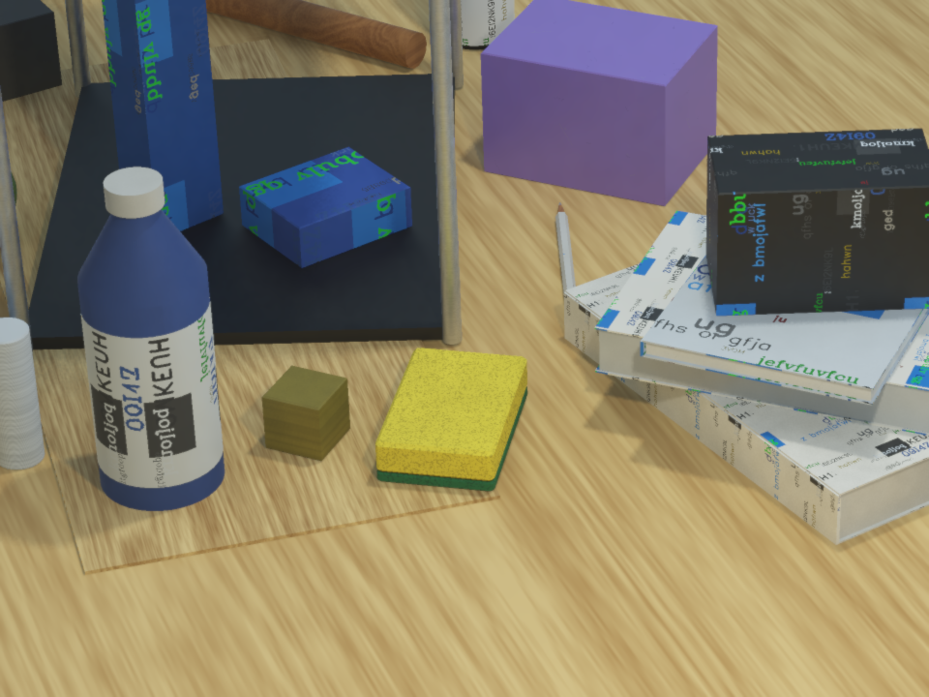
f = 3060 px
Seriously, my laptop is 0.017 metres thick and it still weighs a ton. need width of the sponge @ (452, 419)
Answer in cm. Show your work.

Distance ≈ 164.6 cm
Opposite edges: (388, 413), (516, 424)
Apparent size = √((516 − 388)² + (424 − 413)²) = 128 px
Actual size = distance × apparent size ÷ focal length = 164.6 × 128 ÷ 3060 = 6.9 cm
